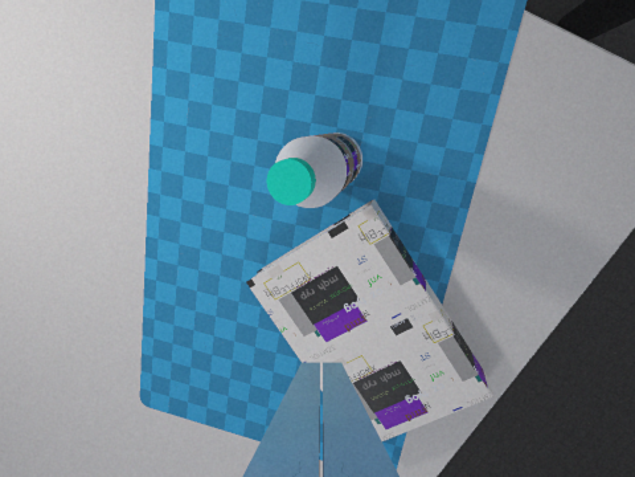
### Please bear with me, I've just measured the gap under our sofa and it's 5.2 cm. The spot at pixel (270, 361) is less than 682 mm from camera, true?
Yep

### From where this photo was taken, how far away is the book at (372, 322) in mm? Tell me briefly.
Somewhere near 432 mm.

